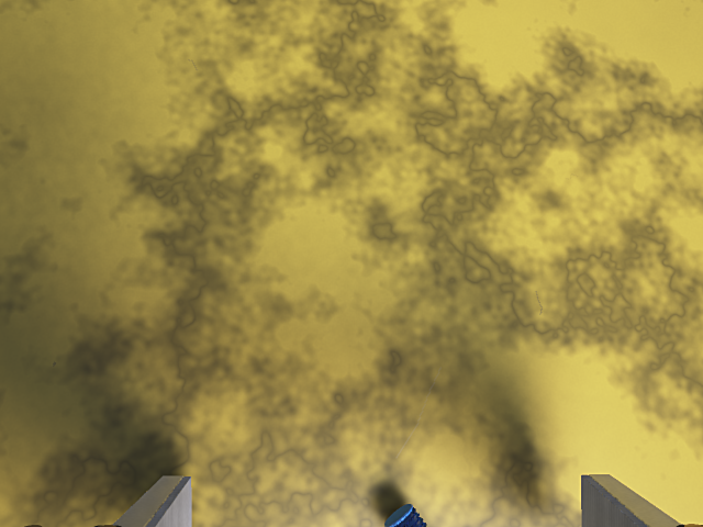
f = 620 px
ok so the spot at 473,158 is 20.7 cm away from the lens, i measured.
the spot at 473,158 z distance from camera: 20.7 cm
